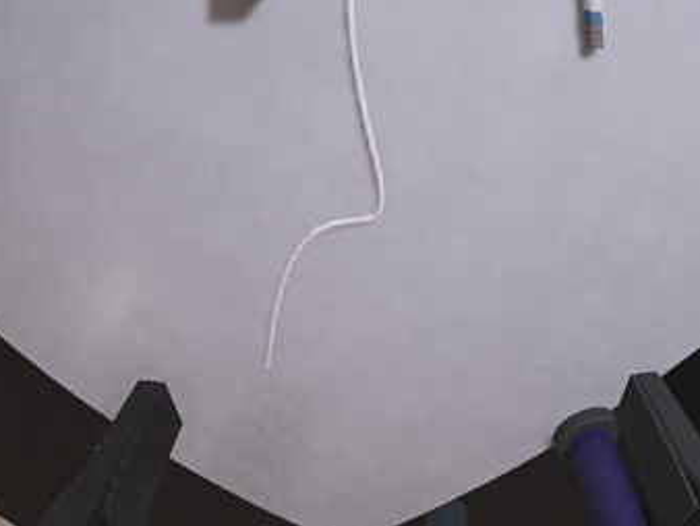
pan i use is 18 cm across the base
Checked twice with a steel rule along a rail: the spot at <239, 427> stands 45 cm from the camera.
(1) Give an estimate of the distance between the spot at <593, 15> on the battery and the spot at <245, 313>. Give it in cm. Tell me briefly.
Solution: Straight line: 33.8 centimetres.
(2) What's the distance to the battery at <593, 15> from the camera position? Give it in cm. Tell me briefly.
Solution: The depth is 23.3 centimetres.
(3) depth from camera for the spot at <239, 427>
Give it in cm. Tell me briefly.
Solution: No need to estimate: it's 45 centimetres.
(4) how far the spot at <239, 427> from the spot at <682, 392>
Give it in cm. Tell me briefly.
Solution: Straight line: 169 centimetres.
